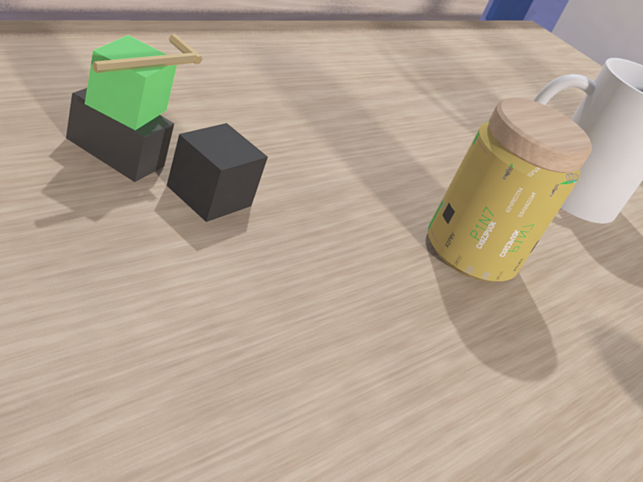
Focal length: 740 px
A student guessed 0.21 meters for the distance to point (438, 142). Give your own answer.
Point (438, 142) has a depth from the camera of 0.617 meters.
